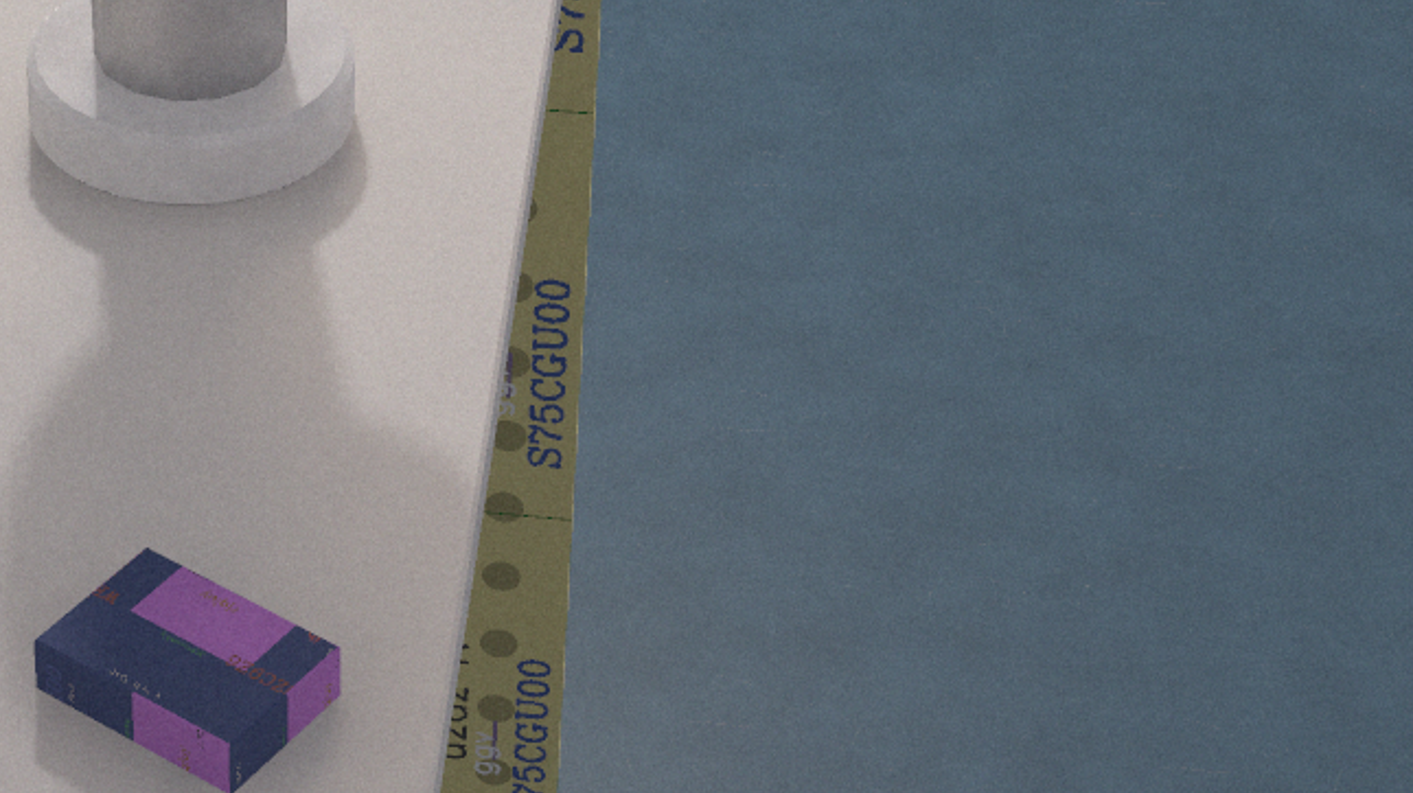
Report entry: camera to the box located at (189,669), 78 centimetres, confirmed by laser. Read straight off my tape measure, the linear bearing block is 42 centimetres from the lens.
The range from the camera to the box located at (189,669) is 78 centimetres.
